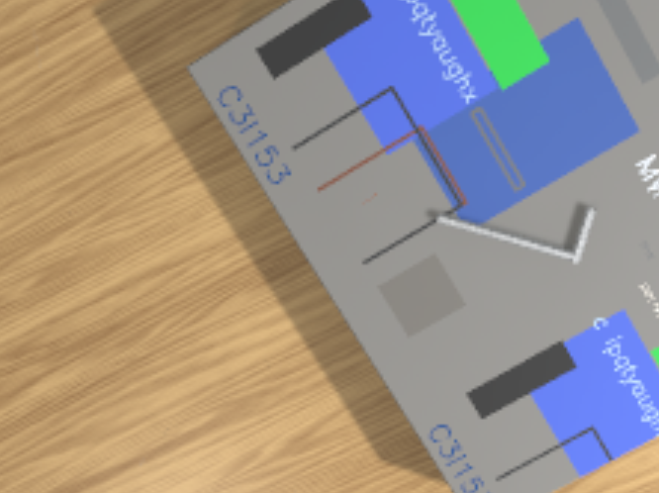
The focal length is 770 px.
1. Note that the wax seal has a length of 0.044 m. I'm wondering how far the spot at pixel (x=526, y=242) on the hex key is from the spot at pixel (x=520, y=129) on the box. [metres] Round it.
0.05
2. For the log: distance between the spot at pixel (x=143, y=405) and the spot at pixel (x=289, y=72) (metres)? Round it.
0.18
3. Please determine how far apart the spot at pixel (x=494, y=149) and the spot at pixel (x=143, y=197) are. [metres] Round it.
0.17
